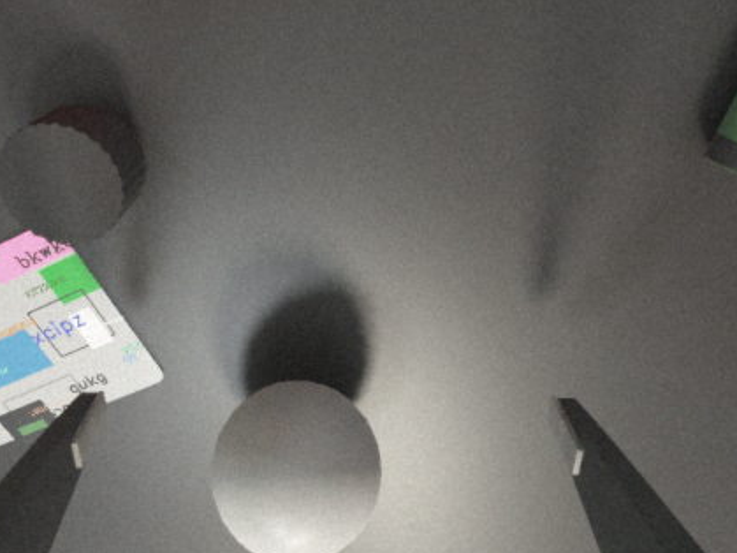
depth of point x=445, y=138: 0.14 m.
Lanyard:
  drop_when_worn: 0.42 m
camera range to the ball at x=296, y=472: 0.139 m.
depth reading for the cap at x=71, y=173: 0.124 m.
